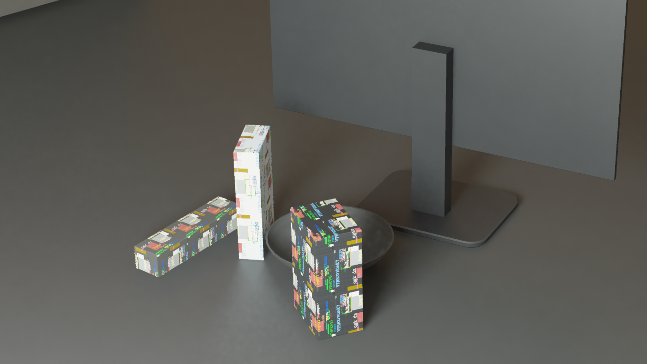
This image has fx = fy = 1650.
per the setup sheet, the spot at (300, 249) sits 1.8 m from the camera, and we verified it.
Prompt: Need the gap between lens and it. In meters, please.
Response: 1.8 m

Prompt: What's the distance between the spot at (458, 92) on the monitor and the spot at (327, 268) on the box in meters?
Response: 0.32 m

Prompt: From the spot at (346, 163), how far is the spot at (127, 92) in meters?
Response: 0.39 m

